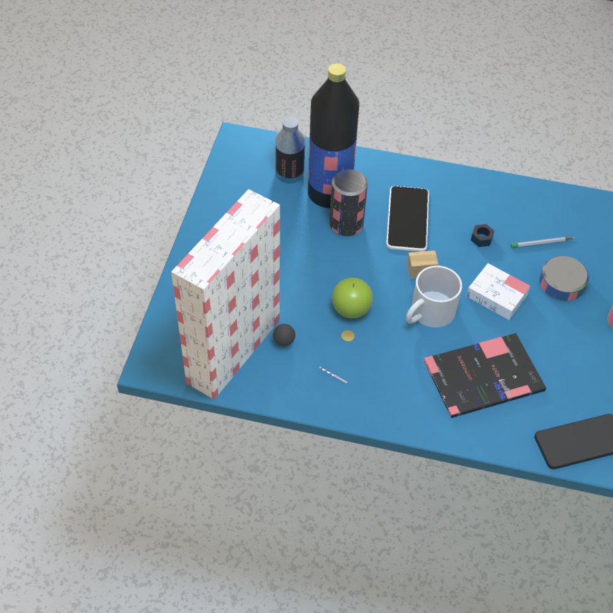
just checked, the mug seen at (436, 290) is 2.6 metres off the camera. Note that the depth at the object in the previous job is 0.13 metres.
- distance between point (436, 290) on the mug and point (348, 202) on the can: 0.3 metres
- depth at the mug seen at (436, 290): 2.6 metres
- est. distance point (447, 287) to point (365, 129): 2.1 metres
